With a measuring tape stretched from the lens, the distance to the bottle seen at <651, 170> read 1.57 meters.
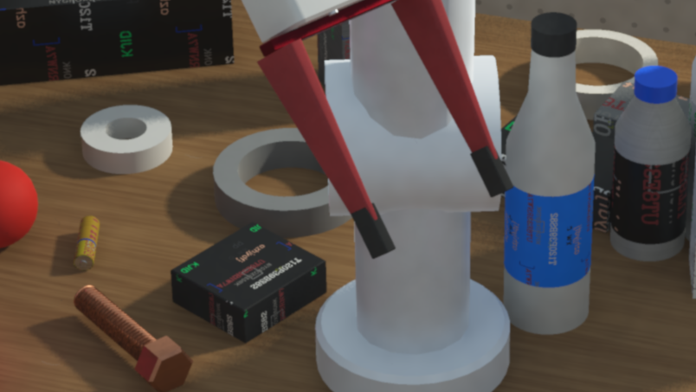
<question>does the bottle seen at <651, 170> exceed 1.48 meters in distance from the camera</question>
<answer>yes</answer>
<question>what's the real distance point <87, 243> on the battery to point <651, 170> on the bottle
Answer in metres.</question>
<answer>0.35 meters</answer>
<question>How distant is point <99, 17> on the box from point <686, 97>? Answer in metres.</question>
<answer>It comes to 0.4 meters.</answer>
